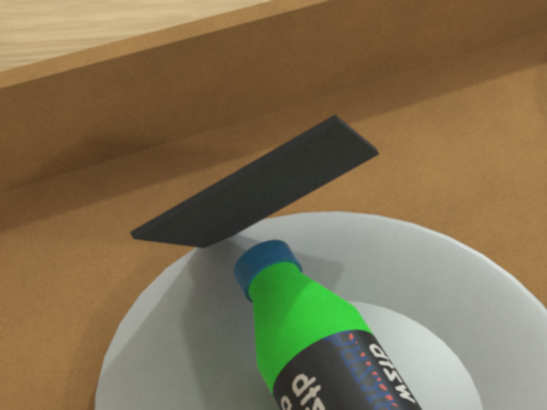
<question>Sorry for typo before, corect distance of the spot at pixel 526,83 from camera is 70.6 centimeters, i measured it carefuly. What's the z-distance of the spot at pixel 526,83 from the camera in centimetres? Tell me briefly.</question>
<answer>I'll go with the given 70.6cm.</answer>
